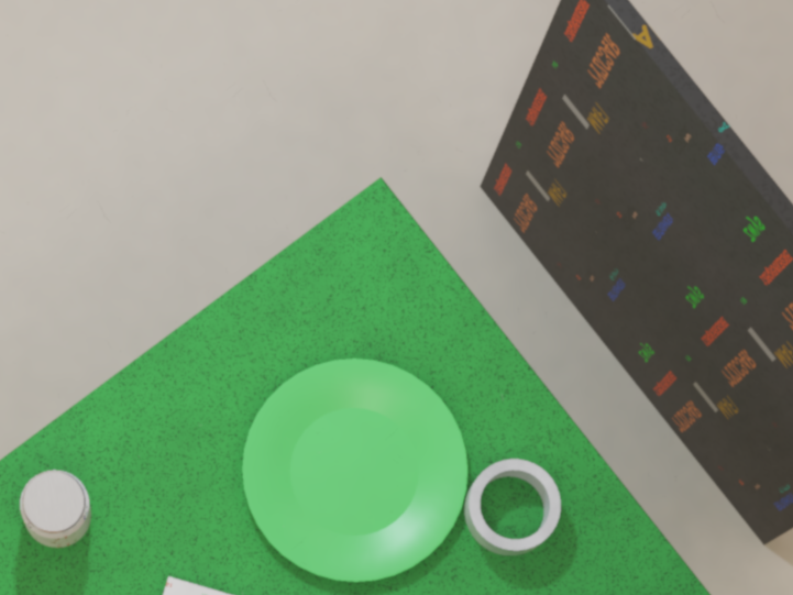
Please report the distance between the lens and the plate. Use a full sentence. The plate is at a depth of 3.06 m.
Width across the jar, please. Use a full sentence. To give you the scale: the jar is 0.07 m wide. The jar has a width of 0.07 m.
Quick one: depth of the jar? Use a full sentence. The jar sits 2.94 m from the camera.
